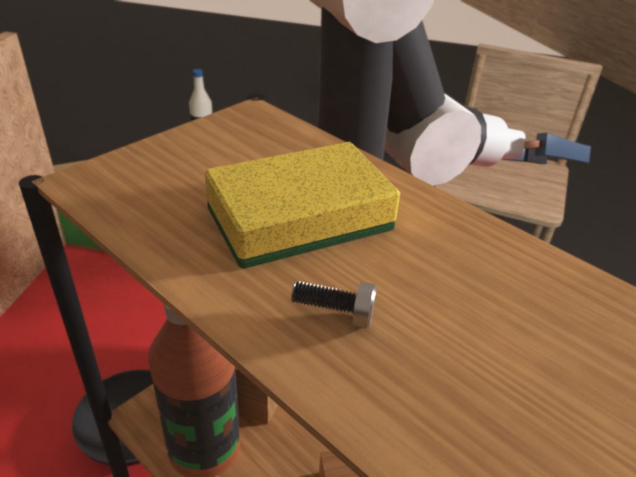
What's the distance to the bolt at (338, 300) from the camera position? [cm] 29.6 cm.
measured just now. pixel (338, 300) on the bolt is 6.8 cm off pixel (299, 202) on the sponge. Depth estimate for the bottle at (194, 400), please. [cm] 44.2 cm.
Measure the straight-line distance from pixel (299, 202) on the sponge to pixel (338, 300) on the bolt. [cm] 6.8 cm.
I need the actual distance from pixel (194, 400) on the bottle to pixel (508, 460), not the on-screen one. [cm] 26.3 cm.
